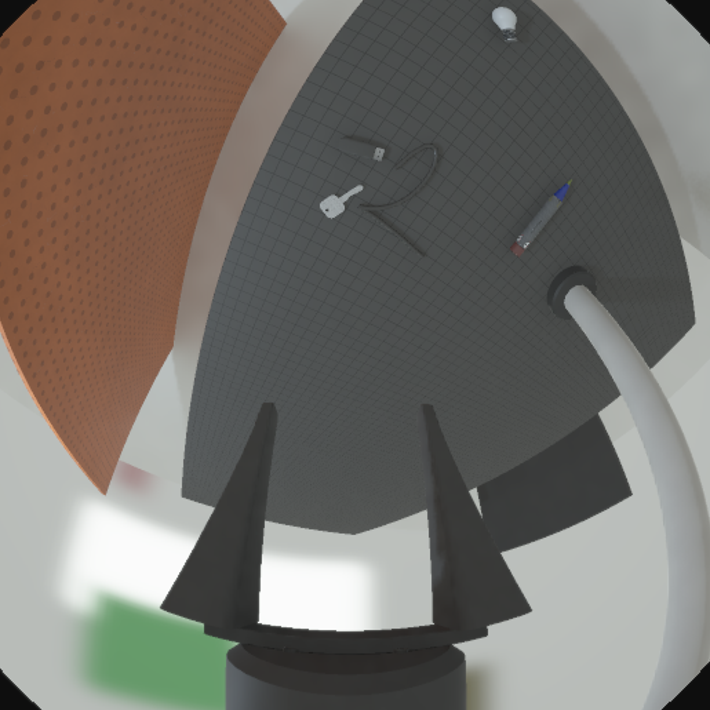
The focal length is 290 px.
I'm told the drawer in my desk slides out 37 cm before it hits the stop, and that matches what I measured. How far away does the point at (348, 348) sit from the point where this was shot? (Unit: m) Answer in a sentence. That's 0.446 m.
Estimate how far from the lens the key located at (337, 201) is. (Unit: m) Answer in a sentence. The depth is 0.29 m.
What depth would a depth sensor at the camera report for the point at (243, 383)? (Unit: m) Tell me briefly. About 0.506 m from the camera.
